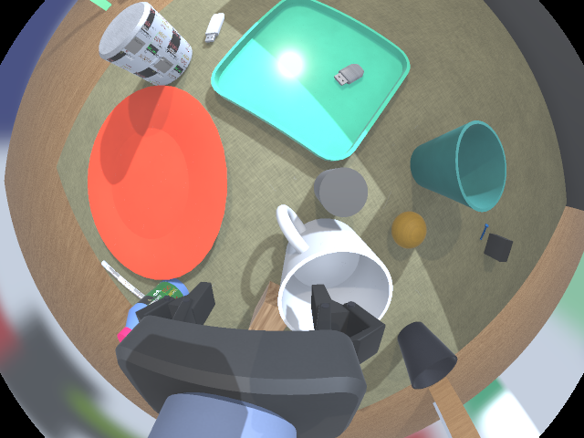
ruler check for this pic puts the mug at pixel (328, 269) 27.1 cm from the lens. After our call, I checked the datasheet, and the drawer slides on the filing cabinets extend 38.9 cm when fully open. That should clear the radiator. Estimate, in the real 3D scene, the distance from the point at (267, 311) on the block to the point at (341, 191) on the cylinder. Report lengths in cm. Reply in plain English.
Straight line: 16.5 cm.
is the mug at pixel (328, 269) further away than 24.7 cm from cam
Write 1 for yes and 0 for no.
1
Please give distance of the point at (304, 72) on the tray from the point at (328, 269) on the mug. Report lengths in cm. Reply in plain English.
I get 26.5 cm.
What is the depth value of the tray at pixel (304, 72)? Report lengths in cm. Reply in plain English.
21.7 cm.
